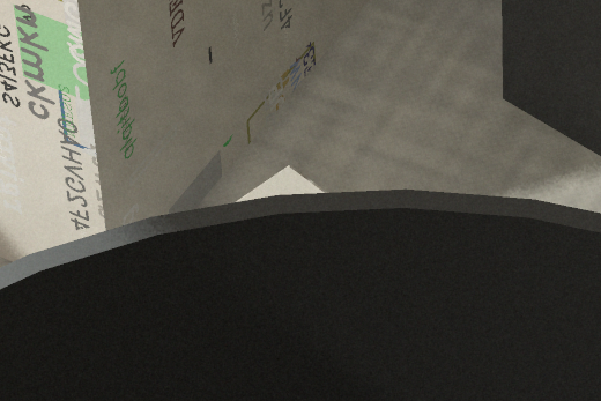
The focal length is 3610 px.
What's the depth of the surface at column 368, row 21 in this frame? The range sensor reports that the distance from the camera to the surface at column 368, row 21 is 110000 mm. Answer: 110000 mm can't be right. It looks like about 576 mm.
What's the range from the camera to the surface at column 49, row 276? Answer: 411 mm
